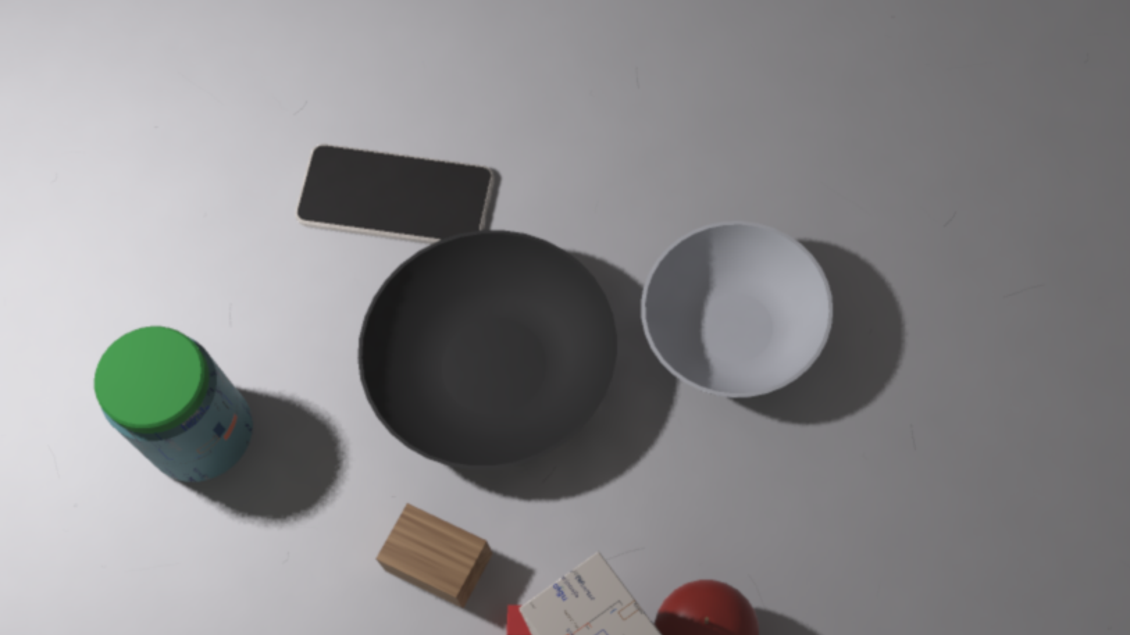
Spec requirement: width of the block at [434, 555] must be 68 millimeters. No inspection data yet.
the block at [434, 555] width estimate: 50 millimeters
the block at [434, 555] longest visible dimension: 70 millimeters
